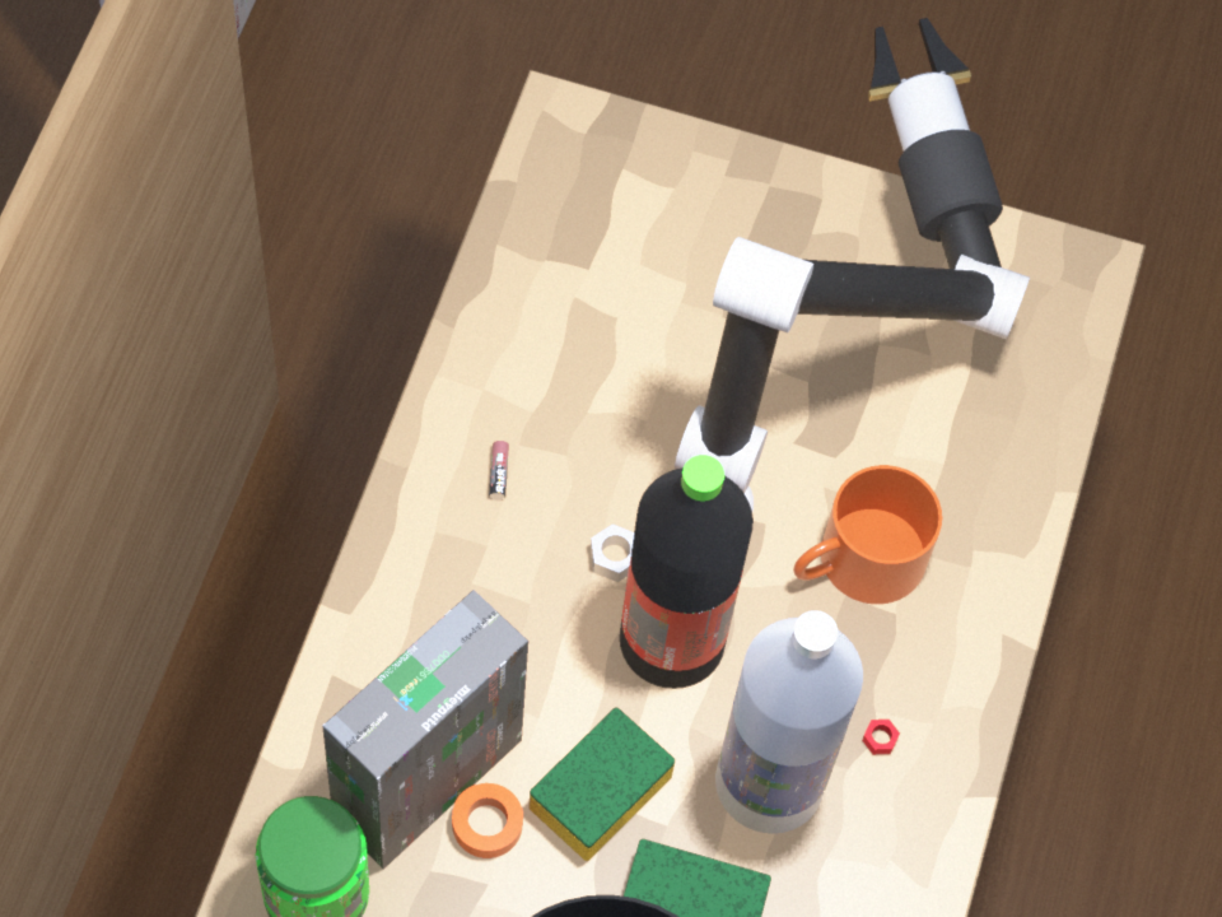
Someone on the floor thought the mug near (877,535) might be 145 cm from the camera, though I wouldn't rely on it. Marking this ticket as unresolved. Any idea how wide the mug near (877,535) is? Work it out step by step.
Distance: about 232.8 cm
Edge pixels: (830, 515), (930, 553)
Span in pixels = sqrt((930 - 830)^2 + (553 - 515)^2) = 107 px
Focal length: about 2760 px
Physical span = distance * span in pixels / focal length = 232.8 * 107 / 2760 = 9.0 cm
